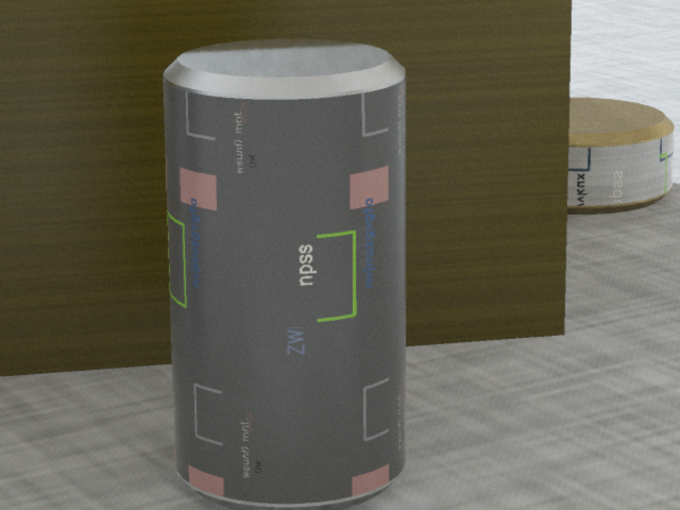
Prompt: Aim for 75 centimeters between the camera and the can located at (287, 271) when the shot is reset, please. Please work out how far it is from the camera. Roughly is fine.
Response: approx. 55 centimeters

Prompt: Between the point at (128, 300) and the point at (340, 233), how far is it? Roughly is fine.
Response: approx. 16 centimeters

